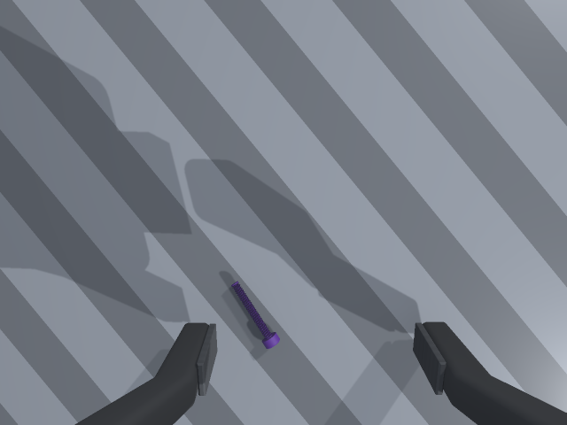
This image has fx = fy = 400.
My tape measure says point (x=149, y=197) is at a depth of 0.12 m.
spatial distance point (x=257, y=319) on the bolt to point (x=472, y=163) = 0.08 m
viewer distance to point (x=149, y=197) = 0.12 m
